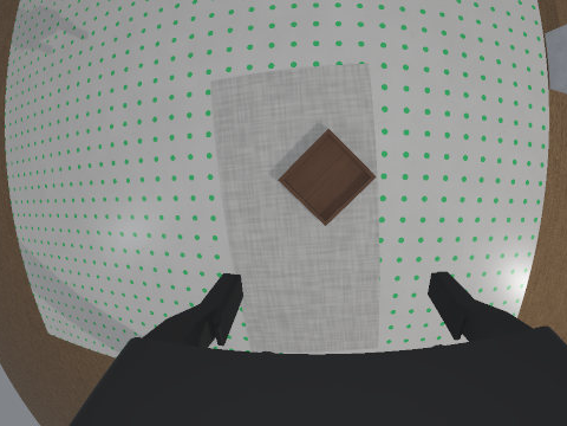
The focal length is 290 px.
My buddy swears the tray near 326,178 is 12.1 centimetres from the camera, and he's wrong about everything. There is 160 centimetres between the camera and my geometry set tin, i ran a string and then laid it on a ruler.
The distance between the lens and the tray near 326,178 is 37.3 centimetres.
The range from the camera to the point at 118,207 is 43.6 centimetres.
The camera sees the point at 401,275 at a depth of 39.3 centimetres.
